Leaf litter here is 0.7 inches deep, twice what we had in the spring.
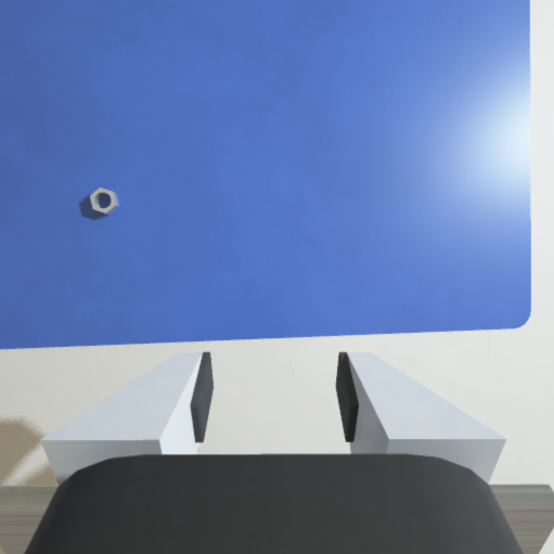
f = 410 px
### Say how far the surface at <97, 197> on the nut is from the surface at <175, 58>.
2.8 inches.

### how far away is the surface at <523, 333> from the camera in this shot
7.8 inches.

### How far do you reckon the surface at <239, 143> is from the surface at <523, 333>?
6.5 inches.

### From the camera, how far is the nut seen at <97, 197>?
6.9 inches.

